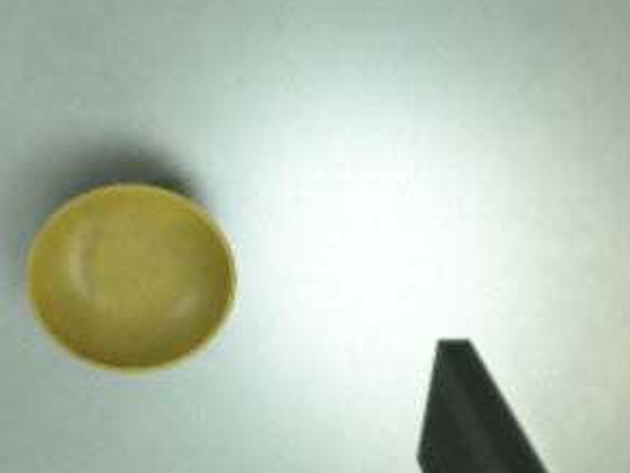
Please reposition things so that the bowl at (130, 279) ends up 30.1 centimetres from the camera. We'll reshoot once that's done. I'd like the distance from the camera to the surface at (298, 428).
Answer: 47.1 centimetres
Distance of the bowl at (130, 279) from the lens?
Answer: 40.8 centimetres
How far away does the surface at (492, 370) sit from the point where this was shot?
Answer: 47.7 centimetres
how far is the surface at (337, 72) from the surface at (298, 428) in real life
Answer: 20.9 centimetres
